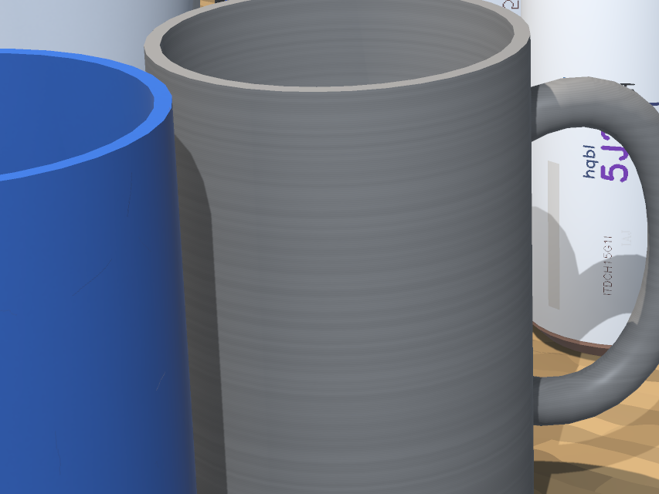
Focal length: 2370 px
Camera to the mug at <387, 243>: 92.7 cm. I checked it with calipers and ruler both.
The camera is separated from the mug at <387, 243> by 92.7 cm.
